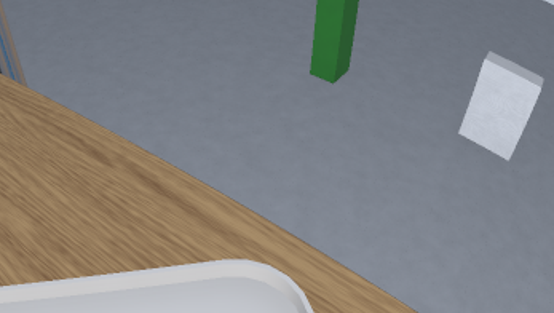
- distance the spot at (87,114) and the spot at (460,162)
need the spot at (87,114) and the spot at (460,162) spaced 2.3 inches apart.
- In the real scene, the spot at (87,114) and the spot at (460,162) are separated by 57.6 inches, point to point.
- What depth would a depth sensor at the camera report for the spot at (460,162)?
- Along the camera's viewing axis, the spot at (460,162) is 70.2 inches out.
